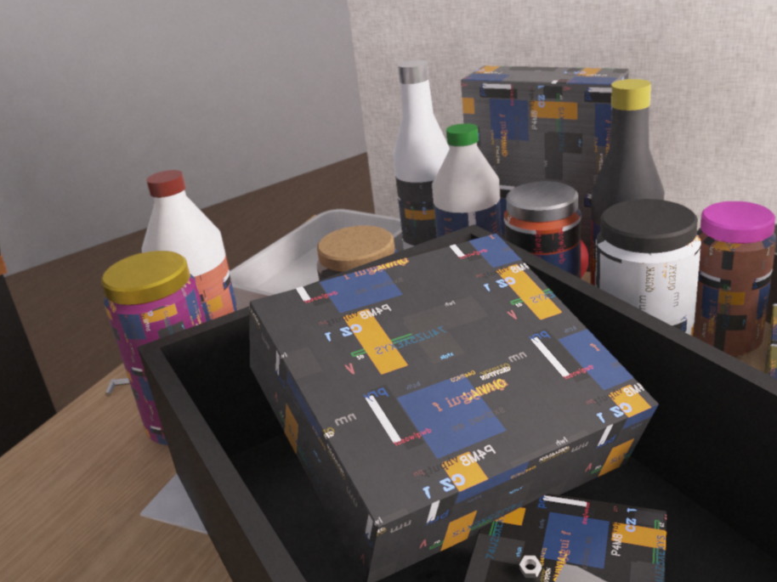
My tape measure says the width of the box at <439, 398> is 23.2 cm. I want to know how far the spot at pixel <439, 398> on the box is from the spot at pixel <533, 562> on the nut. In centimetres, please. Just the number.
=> 11.7
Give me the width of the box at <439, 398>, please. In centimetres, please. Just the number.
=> 23.2
